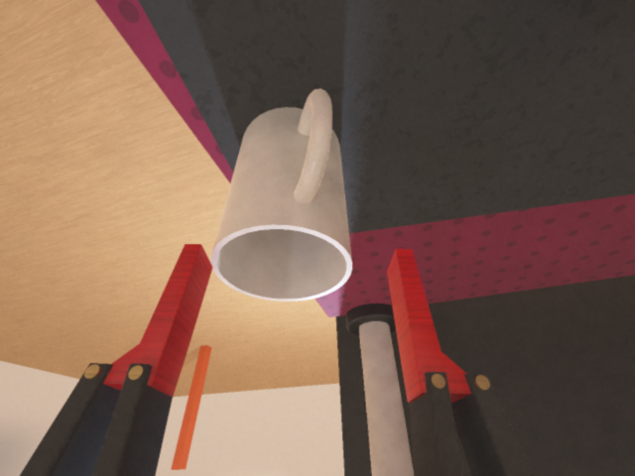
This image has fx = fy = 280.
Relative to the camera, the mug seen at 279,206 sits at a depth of 0.137m.
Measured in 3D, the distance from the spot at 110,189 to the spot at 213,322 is 1.472m.
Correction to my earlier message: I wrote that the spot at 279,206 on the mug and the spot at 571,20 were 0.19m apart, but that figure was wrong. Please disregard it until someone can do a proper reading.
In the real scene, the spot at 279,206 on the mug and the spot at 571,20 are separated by 0.197m, point to point.
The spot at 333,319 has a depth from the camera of 2.346m.
